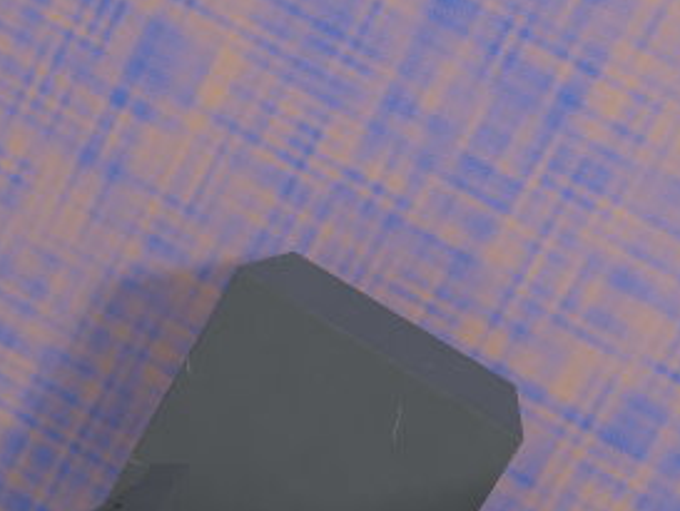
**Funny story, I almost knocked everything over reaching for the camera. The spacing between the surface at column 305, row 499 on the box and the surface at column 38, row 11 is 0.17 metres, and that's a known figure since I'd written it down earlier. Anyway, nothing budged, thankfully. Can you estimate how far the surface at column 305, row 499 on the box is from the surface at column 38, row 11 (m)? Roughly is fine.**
0.17 metres

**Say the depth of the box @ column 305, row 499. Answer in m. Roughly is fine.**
~0.2 metres

